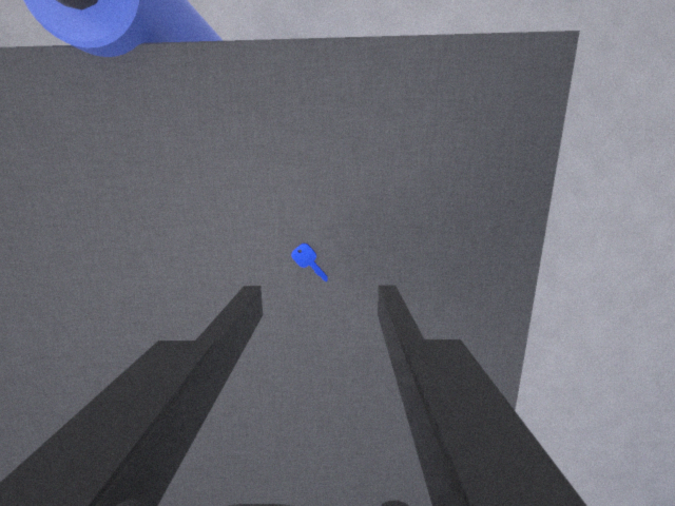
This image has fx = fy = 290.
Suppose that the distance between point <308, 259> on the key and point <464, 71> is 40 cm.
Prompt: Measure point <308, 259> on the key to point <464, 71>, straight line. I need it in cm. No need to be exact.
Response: 40 cm

